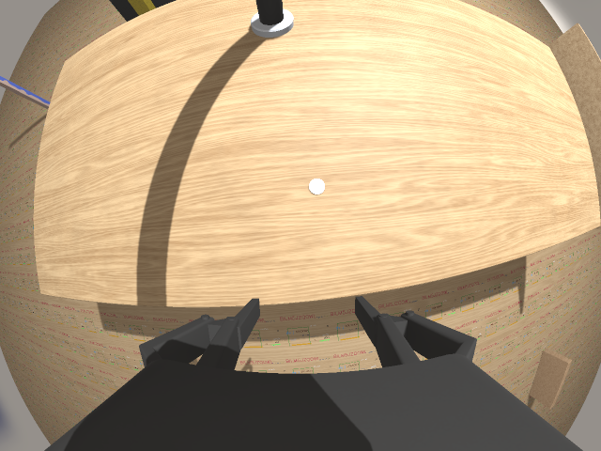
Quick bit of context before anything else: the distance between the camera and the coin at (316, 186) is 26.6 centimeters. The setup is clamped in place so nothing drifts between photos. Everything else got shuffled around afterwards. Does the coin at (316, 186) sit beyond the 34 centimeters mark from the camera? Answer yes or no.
No.
